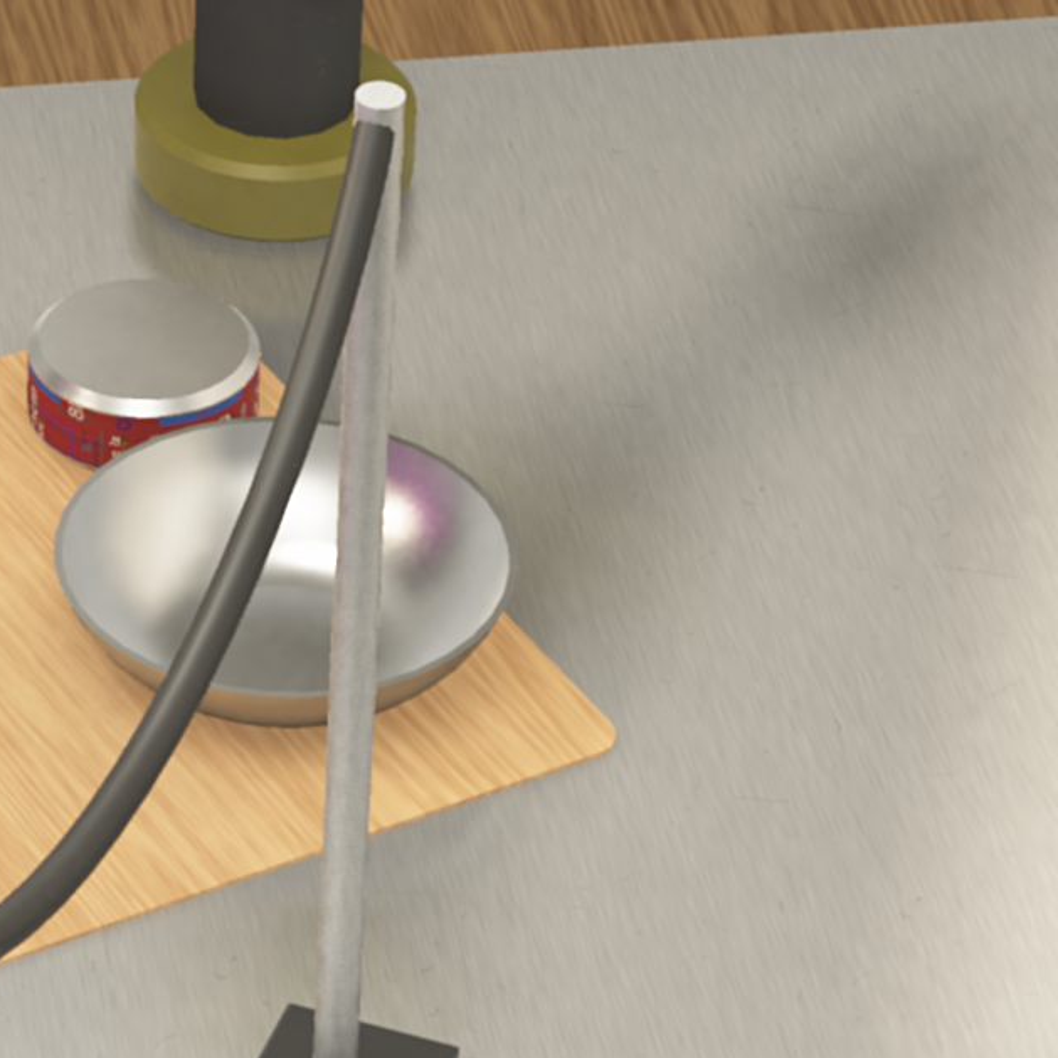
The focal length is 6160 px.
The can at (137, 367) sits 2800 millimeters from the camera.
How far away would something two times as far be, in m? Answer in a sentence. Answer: That comes to 5.6 metres.
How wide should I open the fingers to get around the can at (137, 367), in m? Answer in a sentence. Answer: The width of the can at (137, 367) is 0.11 metres.
